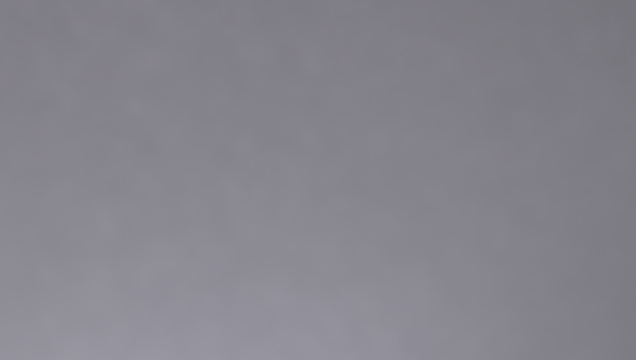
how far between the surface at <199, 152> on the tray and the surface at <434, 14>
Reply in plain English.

Straight-line distance, the surface at <199, 152> on the tray to the surface at <434, 14>: 51 mm.

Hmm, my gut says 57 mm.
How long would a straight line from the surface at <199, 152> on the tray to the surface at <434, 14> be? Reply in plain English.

The direct distance between the surface at <199, 152> on the tray and the surface at <434, 14> works out to 51 mm.

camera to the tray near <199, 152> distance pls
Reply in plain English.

The tray near <199, 152> is at a depth of 196 mm.

